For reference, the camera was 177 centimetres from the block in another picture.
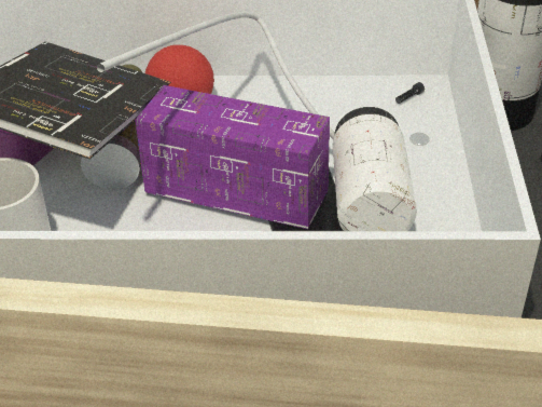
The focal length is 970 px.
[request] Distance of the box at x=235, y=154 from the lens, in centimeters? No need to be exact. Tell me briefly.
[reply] It's 88 centimetres away.
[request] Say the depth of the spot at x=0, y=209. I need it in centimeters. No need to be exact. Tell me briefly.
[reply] I'd estimate 81 centimetres.
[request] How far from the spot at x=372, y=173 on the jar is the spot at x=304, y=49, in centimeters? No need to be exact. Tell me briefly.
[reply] Straight line: 29 centimetres.
